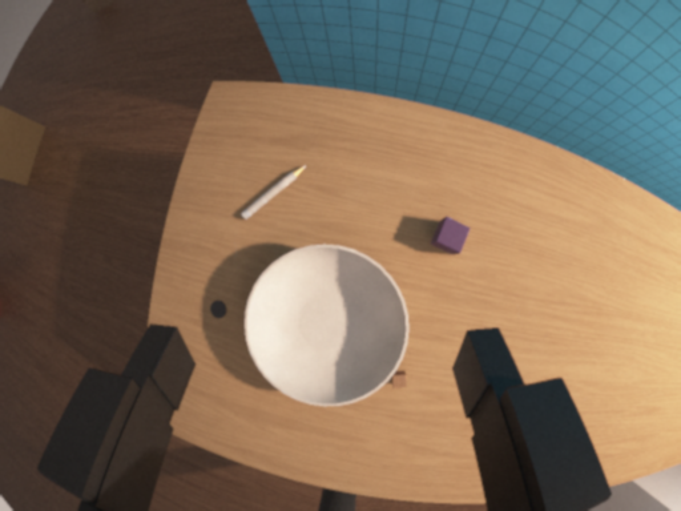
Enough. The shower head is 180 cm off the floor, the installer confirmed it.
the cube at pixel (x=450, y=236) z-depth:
33 cm
